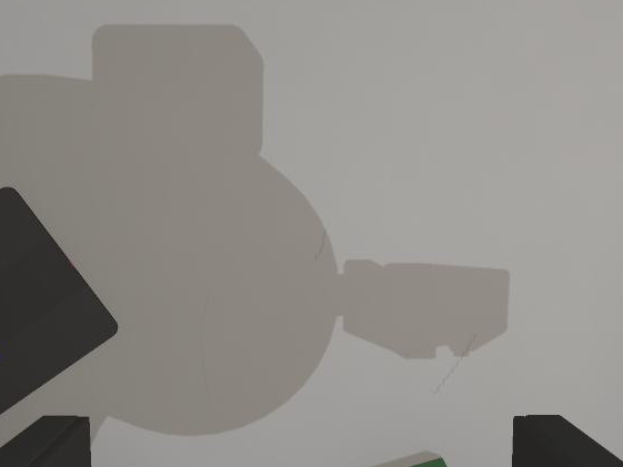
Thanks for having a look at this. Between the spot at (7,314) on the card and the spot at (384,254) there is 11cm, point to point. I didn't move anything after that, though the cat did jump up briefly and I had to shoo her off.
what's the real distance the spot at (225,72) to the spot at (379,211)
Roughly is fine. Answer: 6cm
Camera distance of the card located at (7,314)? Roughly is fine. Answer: 13cm
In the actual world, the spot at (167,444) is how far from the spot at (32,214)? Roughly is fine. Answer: 8cm
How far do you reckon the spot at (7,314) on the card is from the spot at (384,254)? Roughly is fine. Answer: 11cm
